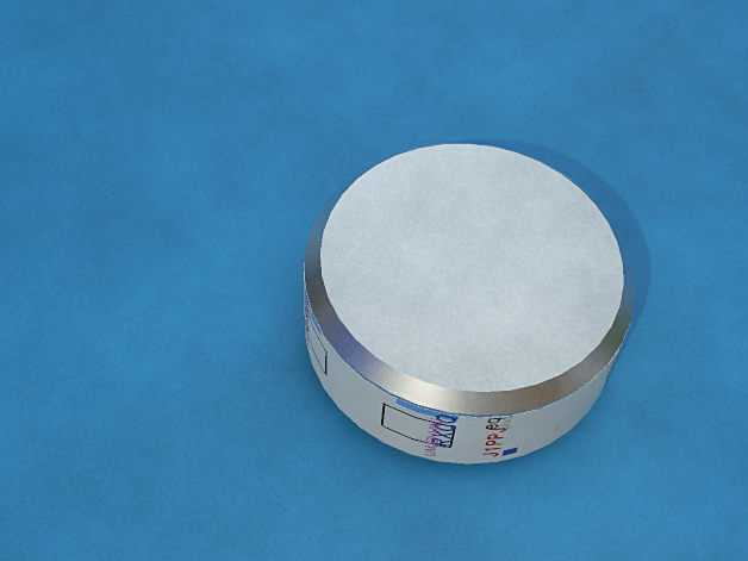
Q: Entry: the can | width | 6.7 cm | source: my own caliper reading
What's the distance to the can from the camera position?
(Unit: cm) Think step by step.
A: Real span: about 6.7 cm (given)
Opposite edges: (305, 304), (633, 304)
Span in the image = 633 - 305 = 328 px
Focal length: about 1110 px
Distance = focal length * real span / span in the image = 1110 * 6.7 / 328 = 22.7 cm
